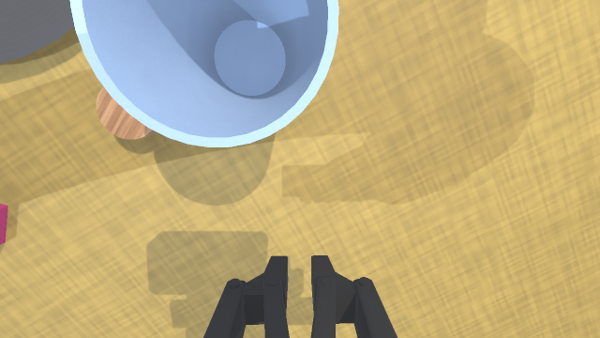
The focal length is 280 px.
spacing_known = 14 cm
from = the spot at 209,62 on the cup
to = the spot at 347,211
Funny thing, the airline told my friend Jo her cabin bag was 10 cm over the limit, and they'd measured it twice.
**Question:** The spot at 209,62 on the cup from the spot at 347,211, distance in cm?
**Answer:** 14 cm

